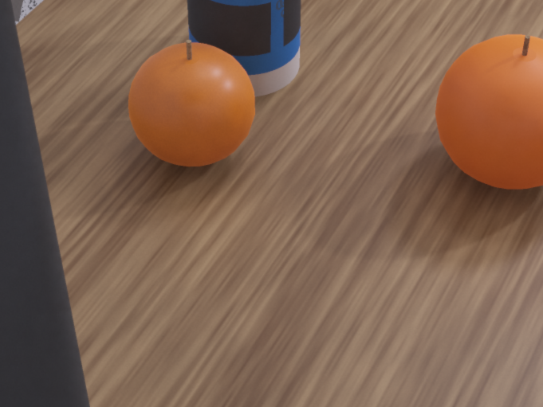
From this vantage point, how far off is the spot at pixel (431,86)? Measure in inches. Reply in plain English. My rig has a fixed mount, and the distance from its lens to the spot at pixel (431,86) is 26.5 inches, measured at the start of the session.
You said it's 26.5 inches.
